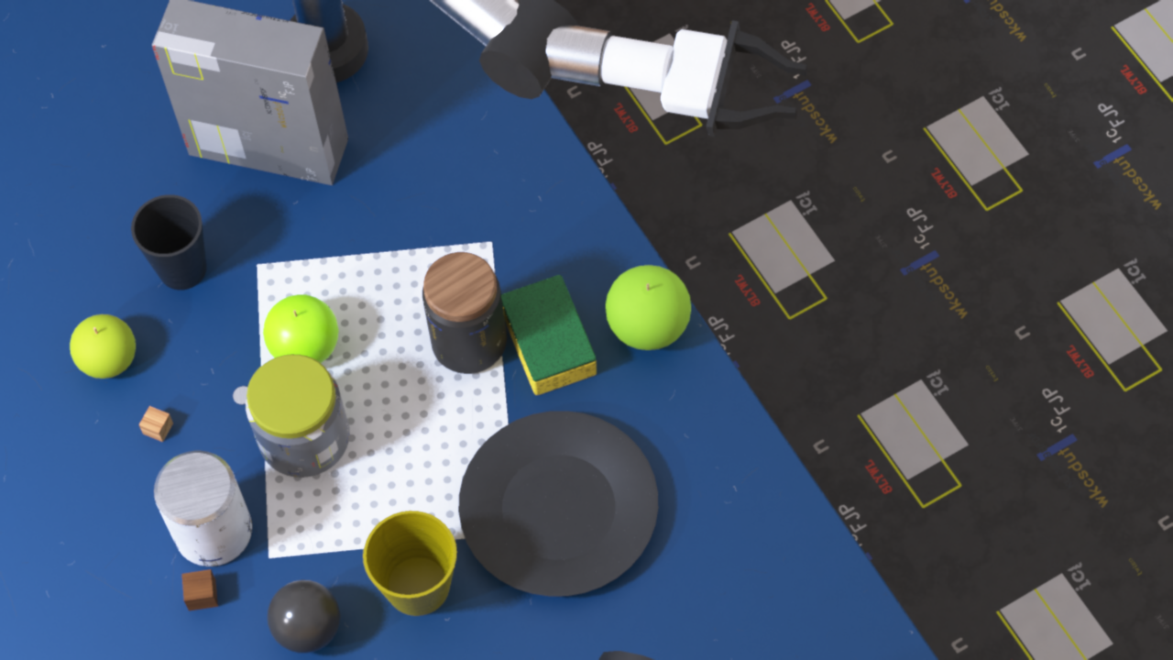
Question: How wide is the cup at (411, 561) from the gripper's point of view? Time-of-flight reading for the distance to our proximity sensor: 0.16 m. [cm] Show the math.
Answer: Distance ~ 227.6 cm
Endpoints: (378, 523), (447, 593)
Apparent size = sqrt((447 - 378)**2 + (593 - 523)**2) = 98 px
Focal length ~ 2500 px
Physical size = distance * apparent size / focal length = 227.6 * 98 / 2500 = 8.9 cm
